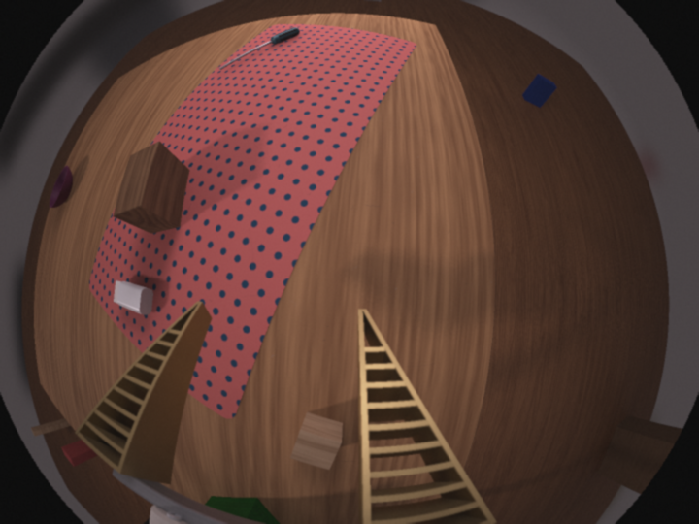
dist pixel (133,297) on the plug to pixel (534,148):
175 centimetres
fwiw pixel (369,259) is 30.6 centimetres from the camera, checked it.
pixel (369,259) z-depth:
30.6 centimetres
